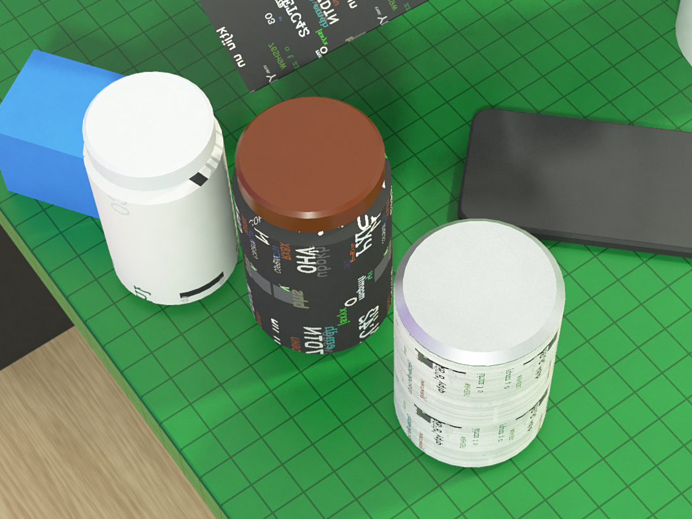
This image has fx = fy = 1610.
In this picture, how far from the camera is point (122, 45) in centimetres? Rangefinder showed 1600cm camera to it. Roughly 91cm. The 1600cm figure must have the wrong number or unit.
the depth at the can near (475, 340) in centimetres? The camera is 67.8cm from the can near (475, 340).
